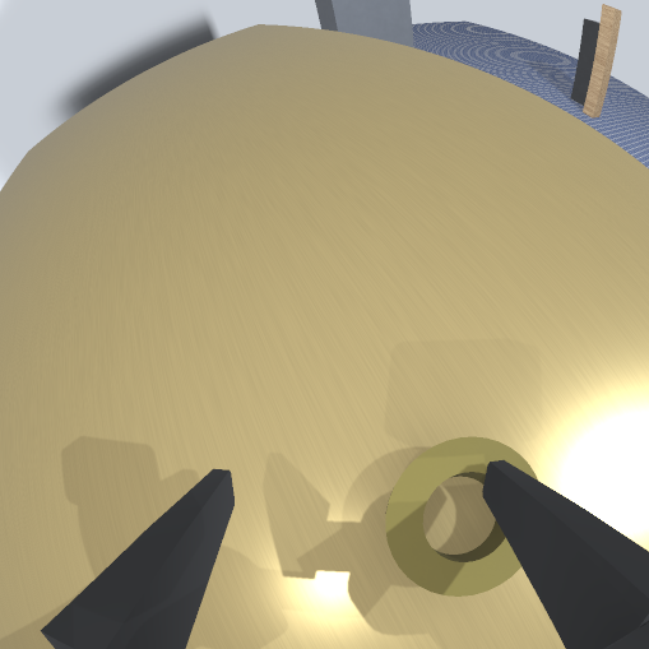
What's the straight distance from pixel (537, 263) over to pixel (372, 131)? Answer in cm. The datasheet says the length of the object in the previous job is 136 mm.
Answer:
17.6
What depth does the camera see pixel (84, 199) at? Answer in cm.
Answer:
31.3
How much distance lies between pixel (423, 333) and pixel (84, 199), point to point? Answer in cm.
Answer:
40.4
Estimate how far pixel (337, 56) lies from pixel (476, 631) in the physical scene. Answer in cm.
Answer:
62.3
